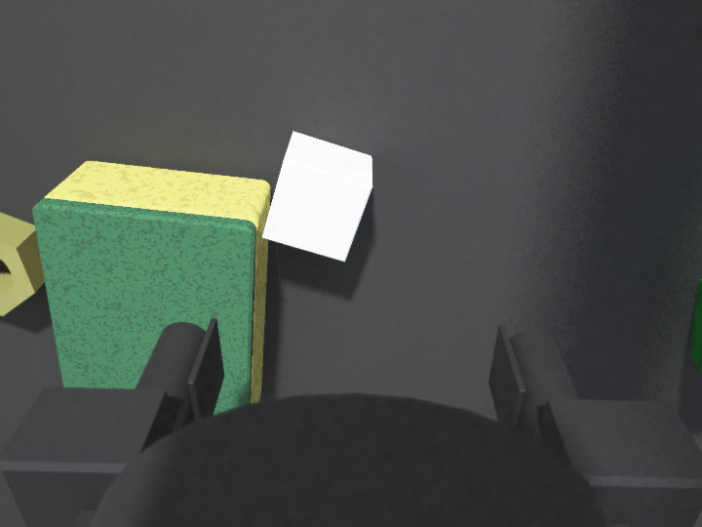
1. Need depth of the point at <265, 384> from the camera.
About 10 inches.
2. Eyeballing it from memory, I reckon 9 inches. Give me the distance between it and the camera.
Approximately 10 inches.
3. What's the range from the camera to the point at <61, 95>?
Estimated at 8 inches.
